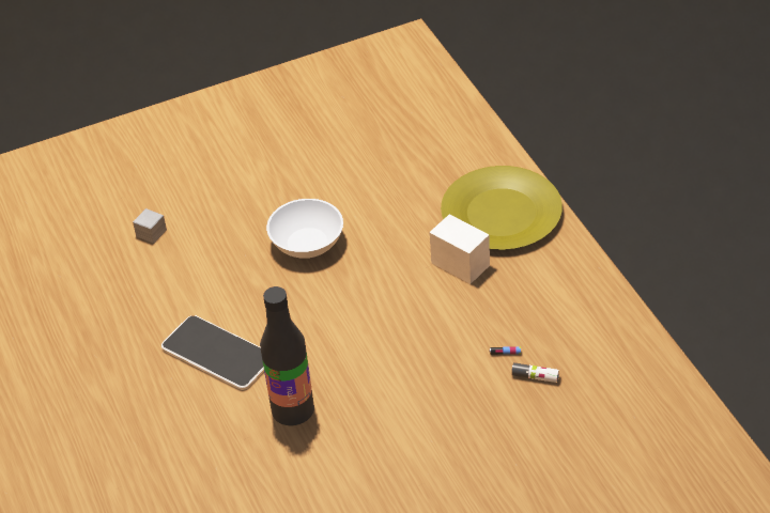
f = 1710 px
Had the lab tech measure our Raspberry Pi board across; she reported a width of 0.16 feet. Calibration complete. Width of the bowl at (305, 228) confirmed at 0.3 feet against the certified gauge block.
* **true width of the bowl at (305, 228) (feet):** 0.3
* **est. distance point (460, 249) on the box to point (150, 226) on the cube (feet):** 1.3
